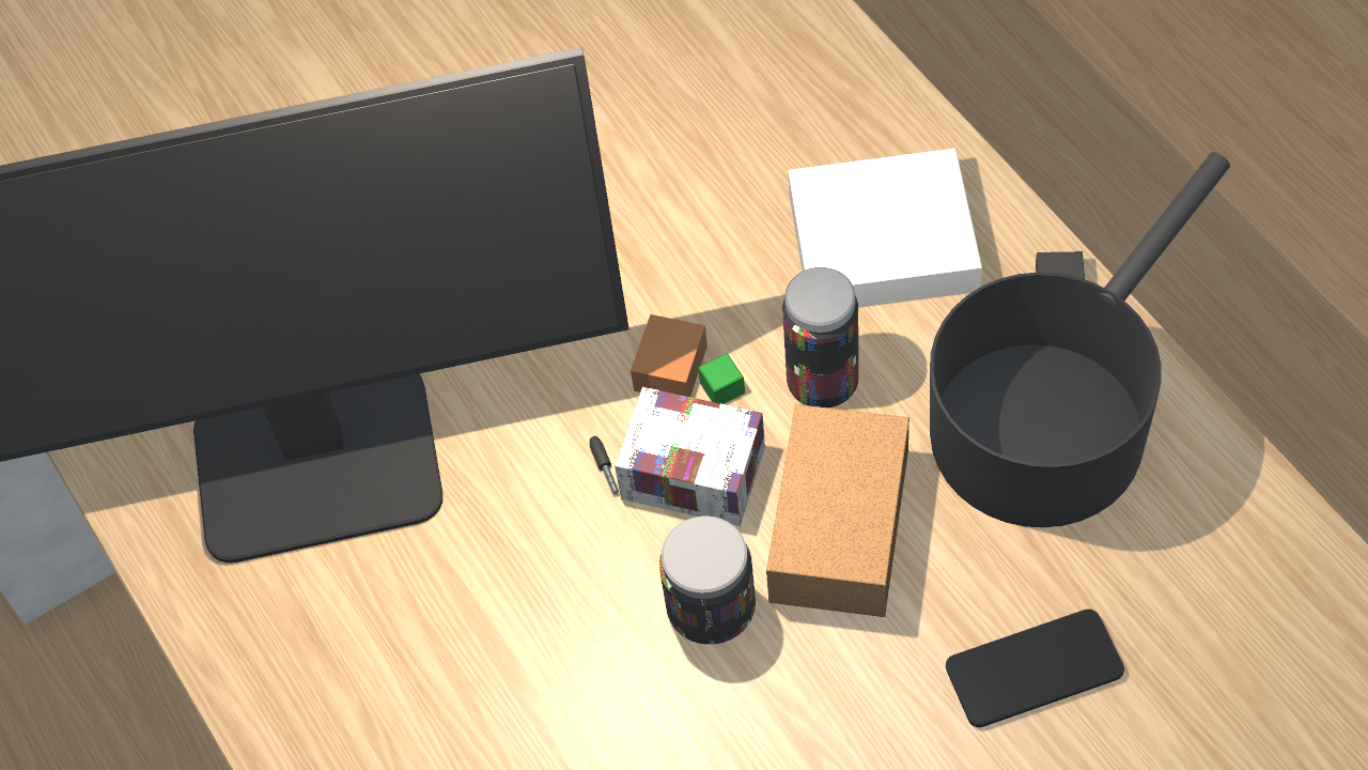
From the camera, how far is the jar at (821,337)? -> approx. 198 centimetres
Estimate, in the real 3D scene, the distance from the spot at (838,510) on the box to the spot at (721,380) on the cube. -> approx. 19 centimetres
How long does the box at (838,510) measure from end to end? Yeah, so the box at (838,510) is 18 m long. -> Roughly 18 centimetres. The 18 m figure must have the wrong number or unit.
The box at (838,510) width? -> approx. 10 centimetres
